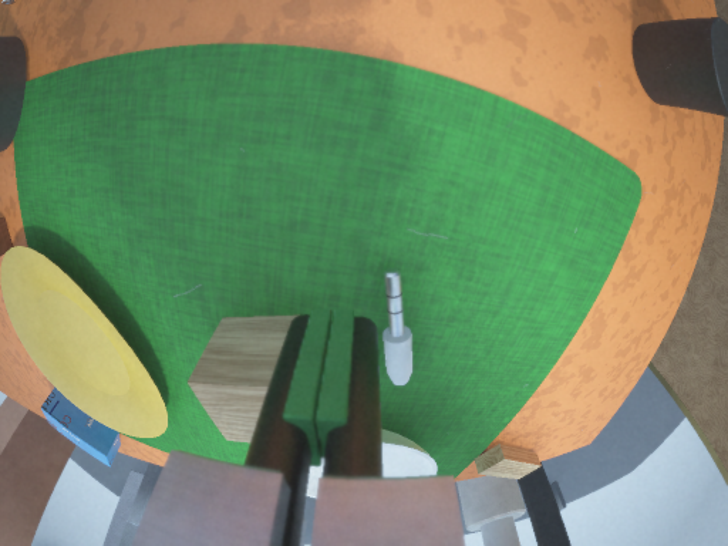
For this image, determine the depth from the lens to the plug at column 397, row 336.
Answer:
Measured from the camera, the plug at column 397, row 336 is 0.118m away.
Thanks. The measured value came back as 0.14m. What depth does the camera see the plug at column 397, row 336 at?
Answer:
Measured from the camera, the plug at column 397, row 336 is 0.14m away.
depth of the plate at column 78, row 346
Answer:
The depth at the plate at column 78, row 346 is 0.157m.
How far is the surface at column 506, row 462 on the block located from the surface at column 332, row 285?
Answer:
Going straight from the surface at column 506, row 462 on the block to the surface at column 332, row 285 covers 0.235m.
